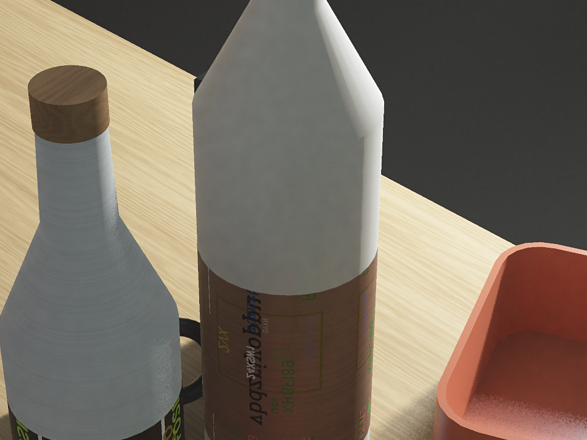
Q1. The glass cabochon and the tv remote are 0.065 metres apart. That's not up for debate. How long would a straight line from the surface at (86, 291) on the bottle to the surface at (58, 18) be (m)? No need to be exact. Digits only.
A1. 0.68

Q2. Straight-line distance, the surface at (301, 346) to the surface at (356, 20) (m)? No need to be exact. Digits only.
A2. 2.11

